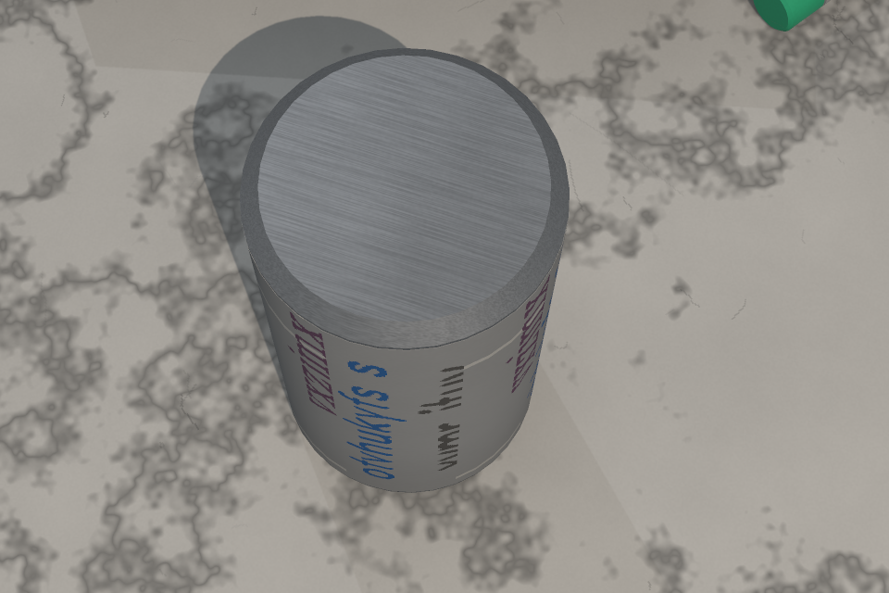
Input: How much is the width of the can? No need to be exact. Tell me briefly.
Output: The physical width of the can comes out to 6 centimetres.
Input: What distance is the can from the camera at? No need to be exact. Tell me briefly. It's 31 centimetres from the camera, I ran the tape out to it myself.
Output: Measured from the camera, the can is 31 centimetres away.
